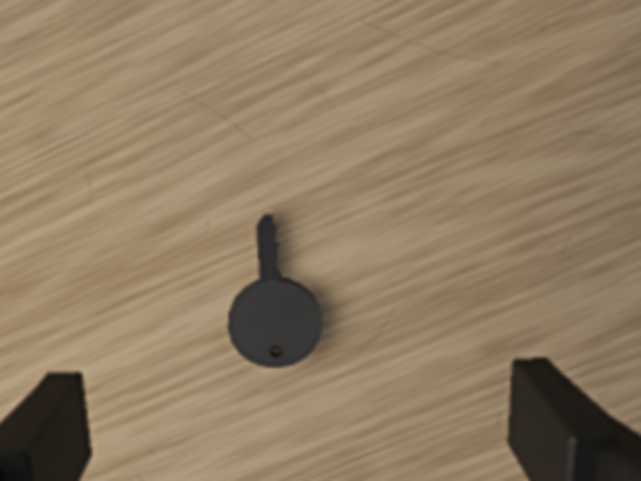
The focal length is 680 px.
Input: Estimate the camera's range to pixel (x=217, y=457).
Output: Around 0.205 metres.
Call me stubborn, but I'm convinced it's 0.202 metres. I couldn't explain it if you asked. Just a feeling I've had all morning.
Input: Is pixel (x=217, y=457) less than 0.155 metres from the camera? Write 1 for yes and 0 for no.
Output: 0
